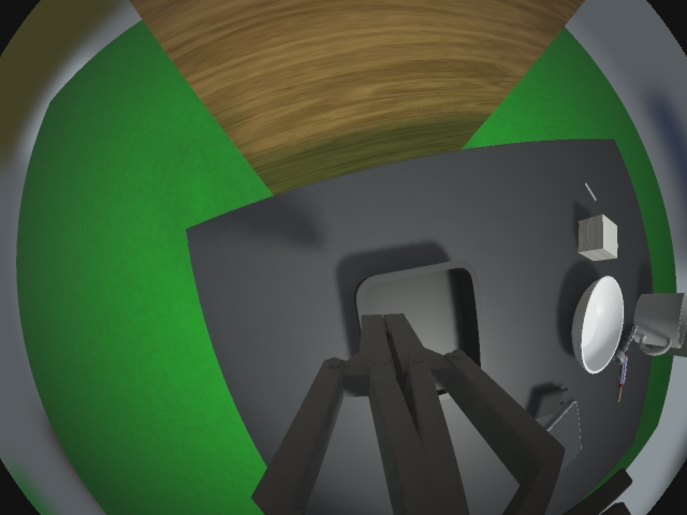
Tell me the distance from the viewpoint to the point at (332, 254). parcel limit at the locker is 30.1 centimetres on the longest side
The depth at the point at (332, 254) is 21 centimetres.

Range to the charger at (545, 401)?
The charger at (545, 401) sits 17.6 centimetres from the camera.

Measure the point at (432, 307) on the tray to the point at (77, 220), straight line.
Straight-line distance, the point at (432, 307) on the tray to the point at (77, 220): 249.7 centimetres.

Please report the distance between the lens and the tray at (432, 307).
The tray at (432, 307) sits 20.3 centimetres from the camera.

